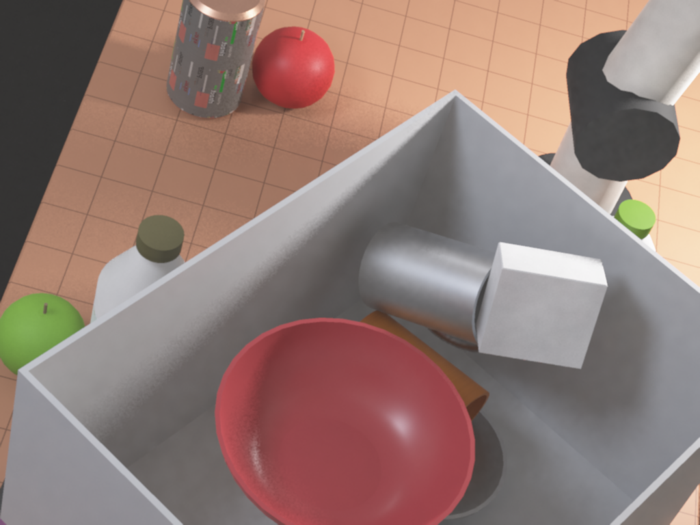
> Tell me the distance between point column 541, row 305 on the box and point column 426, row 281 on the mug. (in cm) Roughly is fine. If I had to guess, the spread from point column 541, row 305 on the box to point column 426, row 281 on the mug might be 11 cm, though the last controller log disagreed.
9 cm
